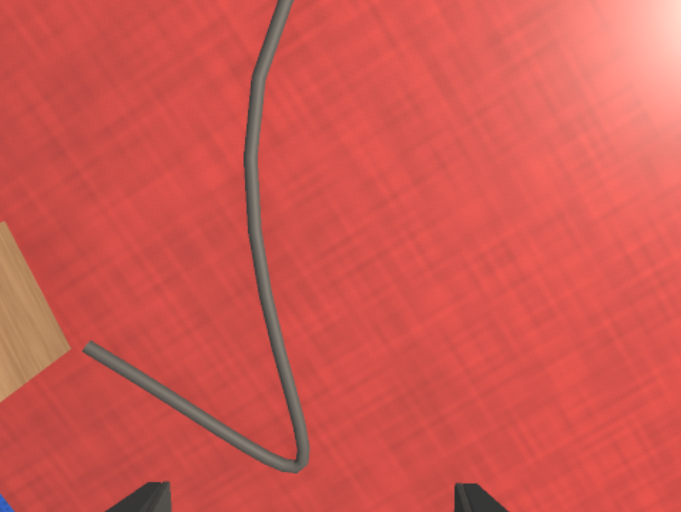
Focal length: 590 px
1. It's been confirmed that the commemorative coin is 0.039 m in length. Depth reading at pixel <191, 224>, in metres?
approx. 0.248 m
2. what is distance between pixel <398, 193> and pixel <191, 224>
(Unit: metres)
approx. 0.088 m
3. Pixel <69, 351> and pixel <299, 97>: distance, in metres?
approx. 0.149 m
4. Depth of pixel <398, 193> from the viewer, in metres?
approx. 0.246 m
